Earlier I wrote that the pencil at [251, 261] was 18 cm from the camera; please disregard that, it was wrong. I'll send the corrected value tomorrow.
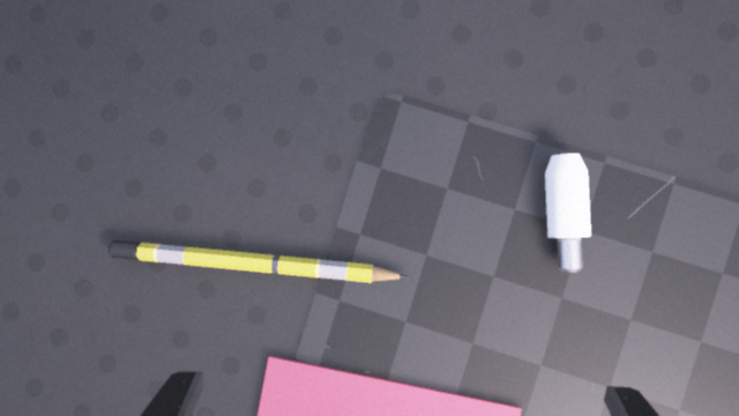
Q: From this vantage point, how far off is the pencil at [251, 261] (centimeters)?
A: 23.8 cm.
